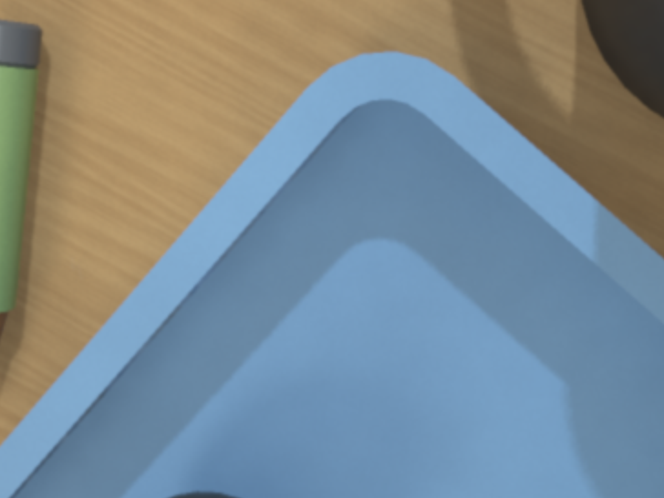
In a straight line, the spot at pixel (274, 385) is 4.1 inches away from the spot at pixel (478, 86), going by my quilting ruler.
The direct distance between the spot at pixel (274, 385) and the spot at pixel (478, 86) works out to 4.1 inches.
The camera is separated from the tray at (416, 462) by 12.1 inches.
